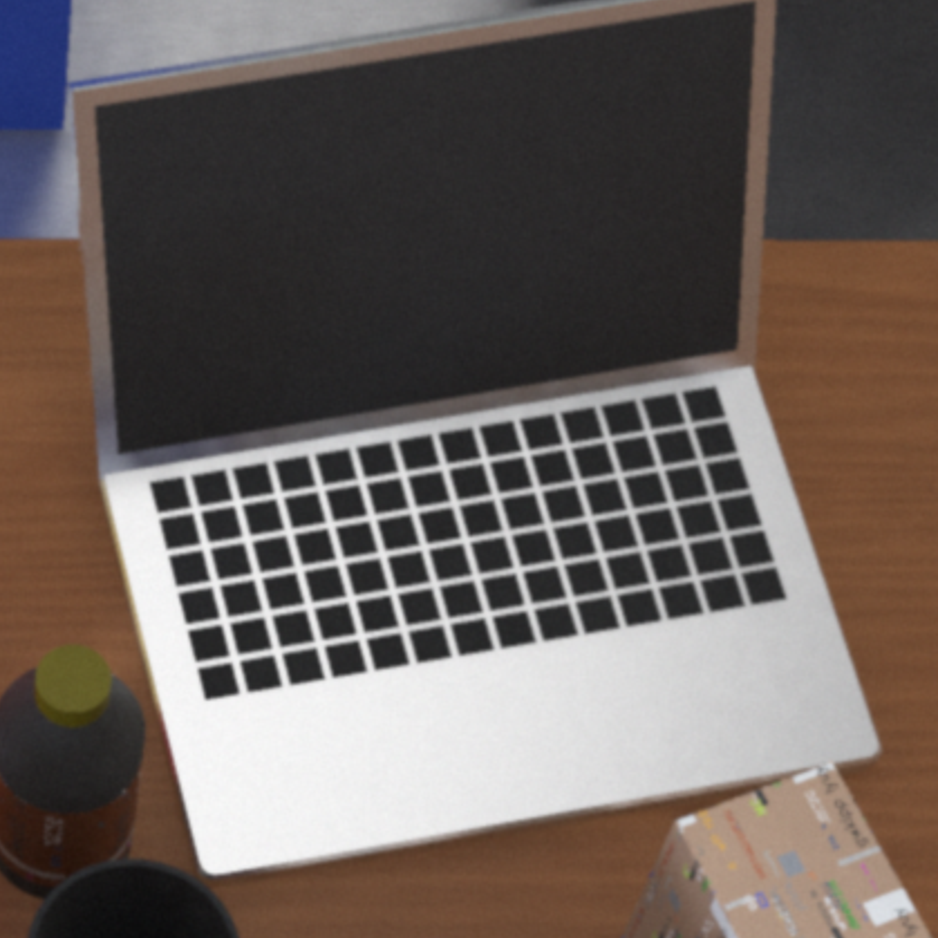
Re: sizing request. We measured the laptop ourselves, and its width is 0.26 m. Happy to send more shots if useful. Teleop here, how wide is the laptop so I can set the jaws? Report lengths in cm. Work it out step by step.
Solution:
Physical size ~ 26.0 cm, as given
There's nothing to calculate: the width is 26.0 cm.
